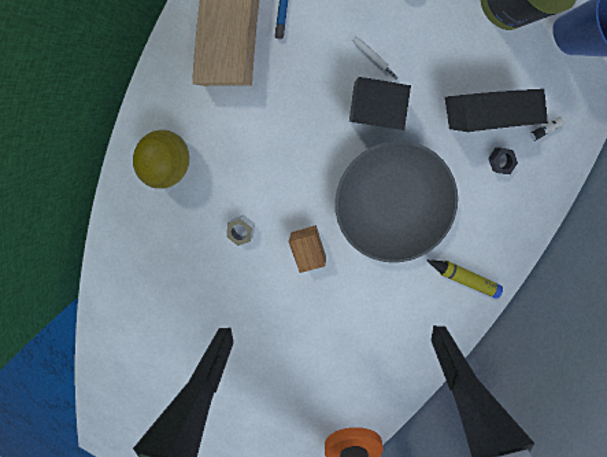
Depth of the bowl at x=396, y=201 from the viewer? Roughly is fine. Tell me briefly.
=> 13in.
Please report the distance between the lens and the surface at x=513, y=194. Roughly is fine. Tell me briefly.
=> Approximately 13in.
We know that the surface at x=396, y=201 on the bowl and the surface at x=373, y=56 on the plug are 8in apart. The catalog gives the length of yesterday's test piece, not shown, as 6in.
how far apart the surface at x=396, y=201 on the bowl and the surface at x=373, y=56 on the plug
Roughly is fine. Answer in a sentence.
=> I get 8in.
